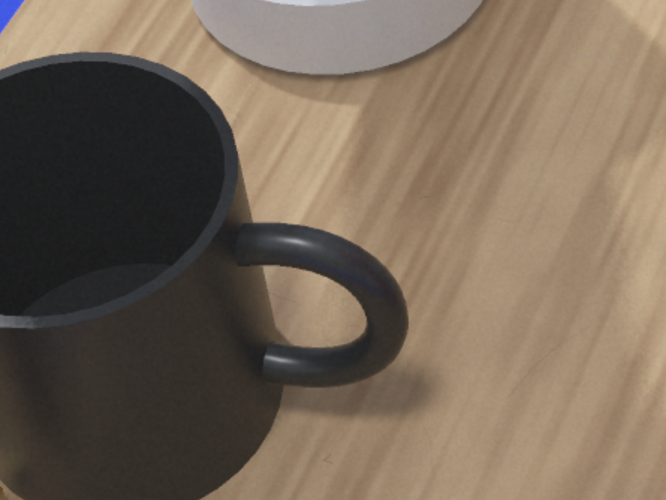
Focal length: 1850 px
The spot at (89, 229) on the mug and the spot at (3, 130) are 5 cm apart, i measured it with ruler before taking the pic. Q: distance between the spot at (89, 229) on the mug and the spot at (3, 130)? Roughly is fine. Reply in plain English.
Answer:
It comes to 5 cm.
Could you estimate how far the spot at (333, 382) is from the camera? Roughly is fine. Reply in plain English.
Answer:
Depth: 48 cm.
